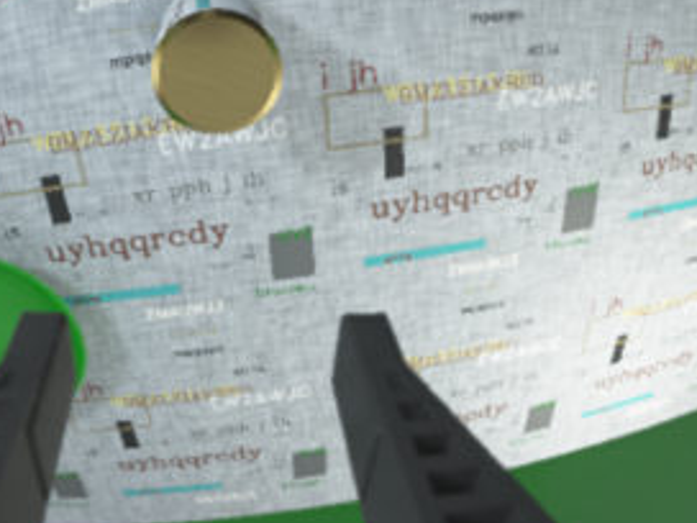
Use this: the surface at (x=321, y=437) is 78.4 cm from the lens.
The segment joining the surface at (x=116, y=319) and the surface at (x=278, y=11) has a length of 35.4 cm.
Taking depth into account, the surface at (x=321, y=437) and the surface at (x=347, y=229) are 29.7 cm apart.
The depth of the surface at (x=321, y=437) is 78.4 cm.
